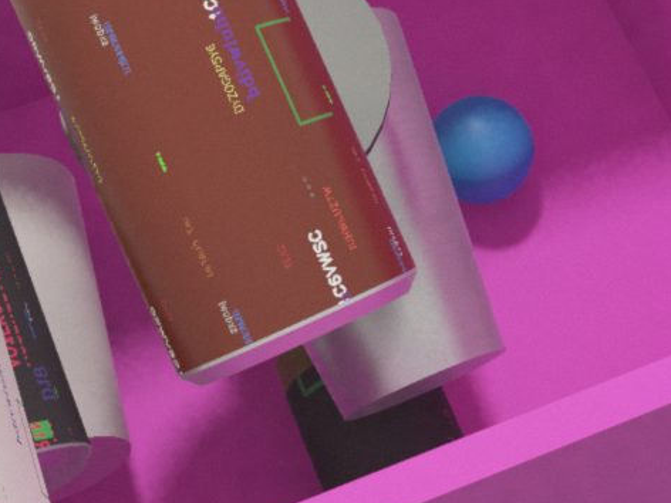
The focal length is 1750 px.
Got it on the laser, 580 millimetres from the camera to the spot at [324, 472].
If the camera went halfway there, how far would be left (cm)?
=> 29 centimetres
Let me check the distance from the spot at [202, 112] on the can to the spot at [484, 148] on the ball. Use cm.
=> 22.5 centimetres
